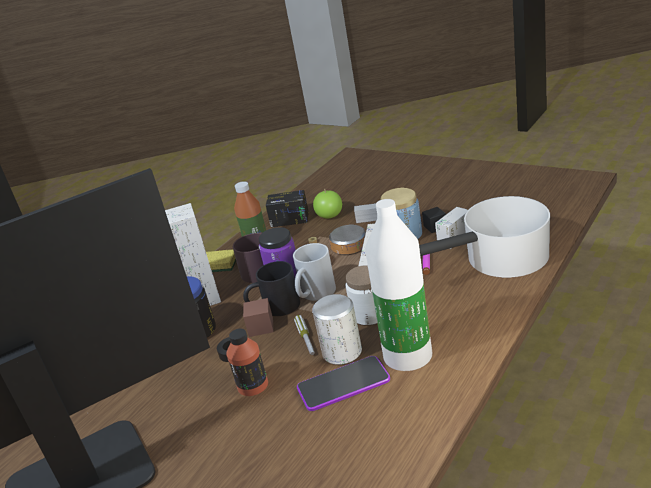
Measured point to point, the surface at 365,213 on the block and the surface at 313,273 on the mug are 0.33 m apart.
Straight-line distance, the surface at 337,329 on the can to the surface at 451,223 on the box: 0.431 m.
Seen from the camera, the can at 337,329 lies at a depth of 1.243 m.
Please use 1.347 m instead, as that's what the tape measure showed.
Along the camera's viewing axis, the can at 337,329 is 1.347 m out.
